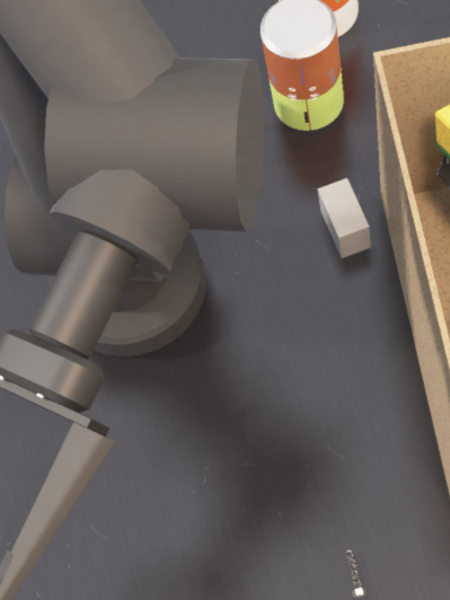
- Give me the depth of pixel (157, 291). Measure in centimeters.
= 105.7
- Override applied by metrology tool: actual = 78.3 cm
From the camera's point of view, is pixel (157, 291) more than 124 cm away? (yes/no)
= no
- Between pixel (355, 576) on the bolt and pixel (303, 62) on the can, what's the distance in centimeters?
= 31.9
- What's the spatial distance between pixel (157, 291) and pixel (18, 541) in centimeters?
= 29.9
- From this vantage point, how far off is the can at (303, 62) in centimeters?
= 77.6
